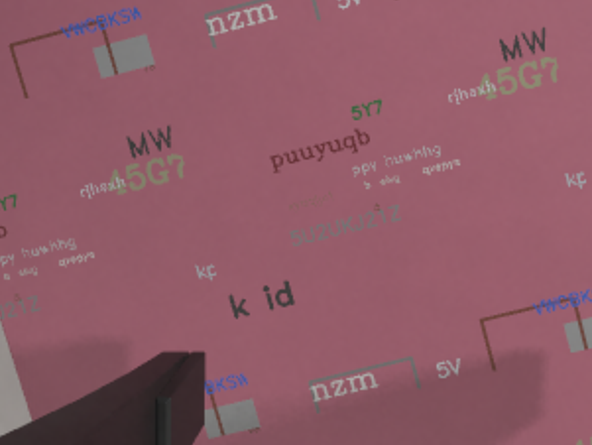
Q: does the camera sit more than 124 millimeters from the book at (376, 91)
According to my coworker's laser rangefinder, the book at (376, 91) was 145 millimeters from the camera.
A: Yes.
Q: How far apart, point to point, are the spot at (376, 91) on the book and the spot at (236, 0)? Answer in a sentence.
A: The Euclidean distance from the spot at (376, 91) on the book to the spot at (236, 0) measures 30 millimeters.
